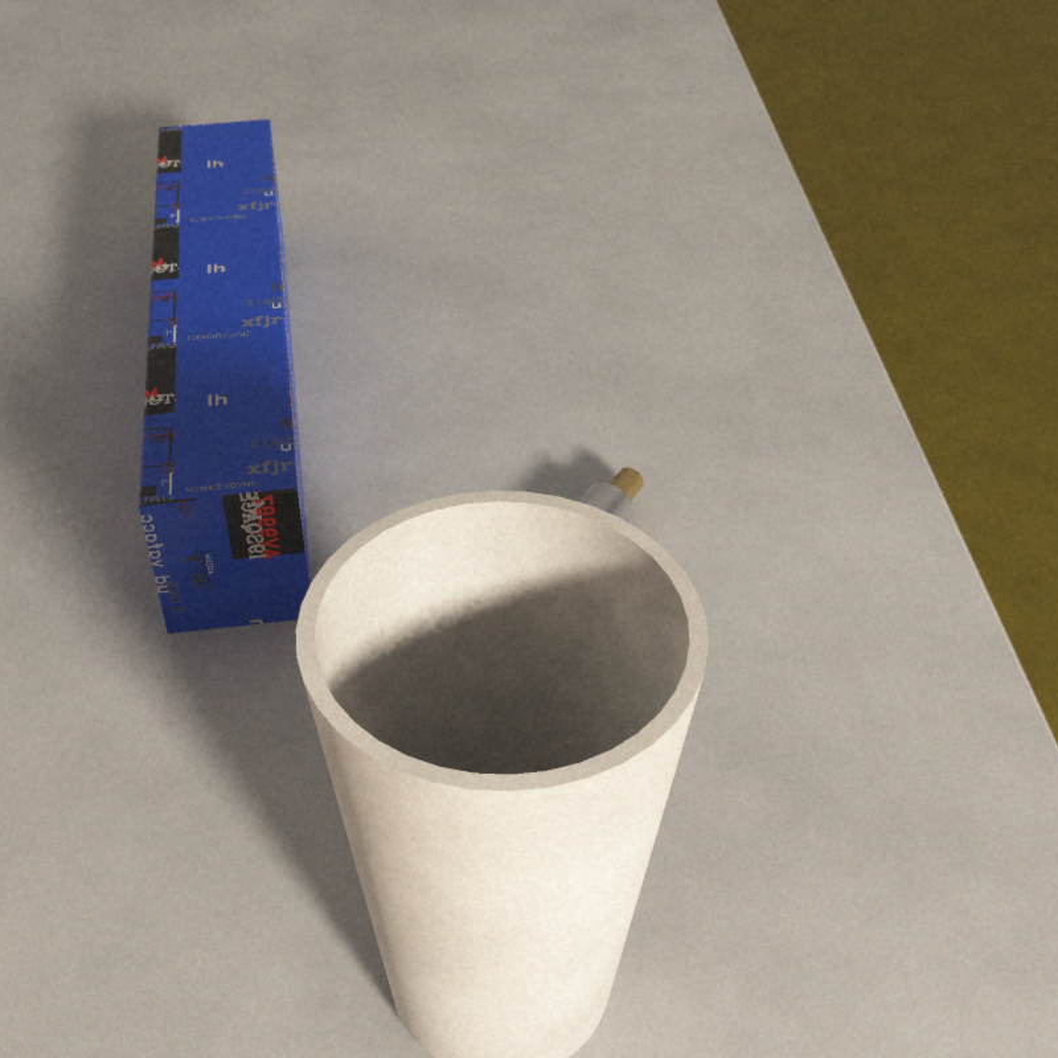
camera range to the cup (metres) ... 0.28
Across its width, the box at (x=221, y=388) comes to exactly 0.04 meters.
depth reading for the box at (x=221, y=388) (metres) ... 0.39
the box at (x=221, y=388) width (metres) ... 0.04
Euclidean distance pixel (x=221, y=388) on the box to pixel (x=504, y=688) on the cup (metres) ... 0.14
